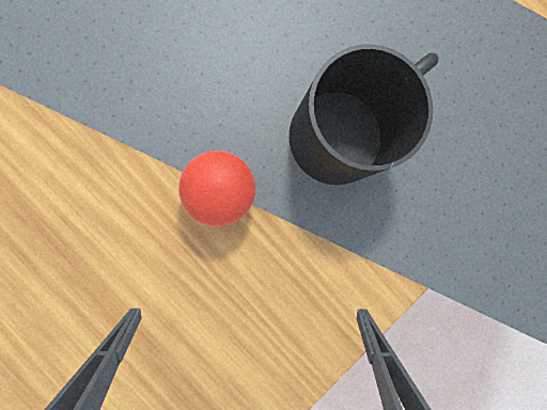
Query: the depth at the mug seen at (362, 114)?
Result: ~0.337 metres
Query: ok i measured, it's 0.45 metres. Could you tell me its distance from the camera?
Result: 0.45 metres
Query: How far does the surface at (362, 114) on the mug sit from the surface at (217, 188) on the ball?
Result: ~0.198 metres
